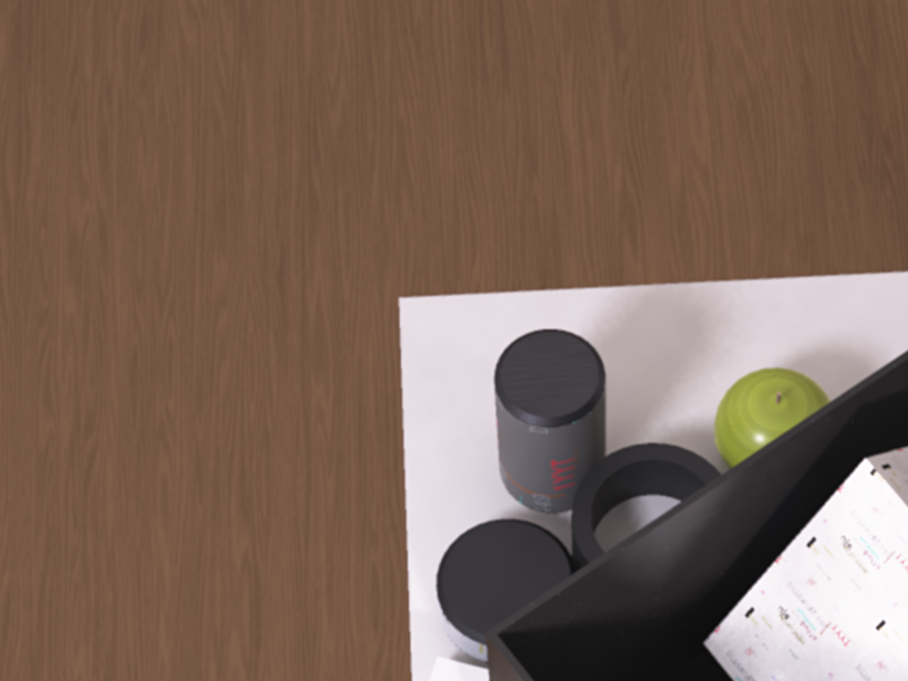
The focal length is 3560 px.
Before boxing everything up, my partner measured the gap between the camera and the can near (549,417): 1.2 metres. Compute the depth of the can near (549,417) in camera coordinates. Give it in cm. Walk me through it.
Depth = 120.0 cm, as given
No estimate is needed, so the answer is 120.0 cm.
